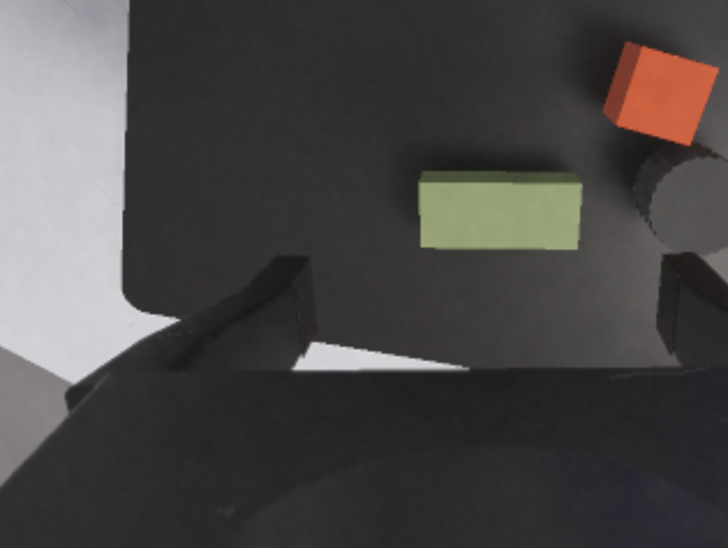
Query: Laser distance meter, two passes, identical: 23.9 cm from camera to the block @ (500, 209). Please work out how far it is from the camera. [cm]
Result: 23.9 cm.
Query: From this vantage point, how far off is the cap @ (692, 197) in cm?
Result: 21.7 cm.
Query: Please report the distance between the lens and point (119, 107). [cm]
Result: 26.6 cm.
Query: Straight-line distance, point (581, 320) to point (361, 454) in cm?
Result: 20 cm.
